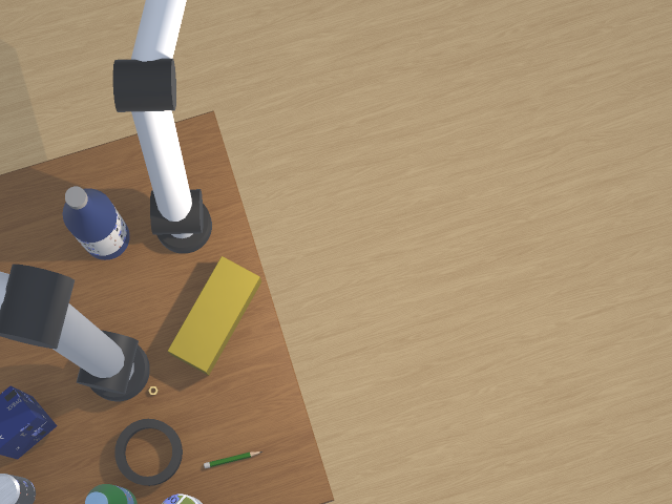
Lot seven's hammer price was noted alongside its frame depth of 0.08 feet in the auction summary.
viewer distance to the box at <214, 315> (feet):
8.2
